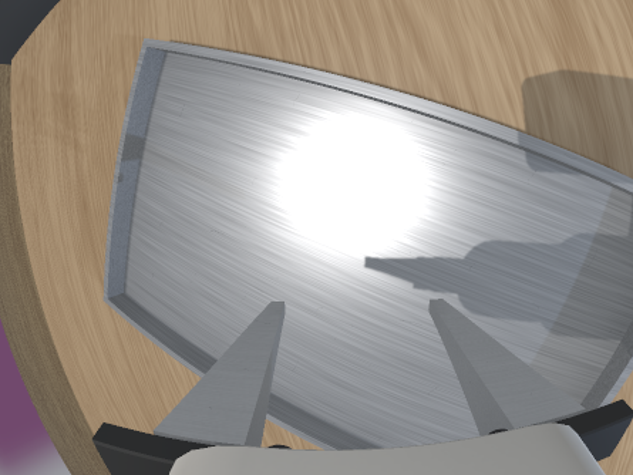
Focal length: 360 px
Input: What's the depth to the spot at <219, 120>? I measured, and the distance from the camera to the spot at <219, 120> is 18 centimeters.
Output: Along the camera's viewing axis, the spot at <219, 120> is 18 centimeters out.
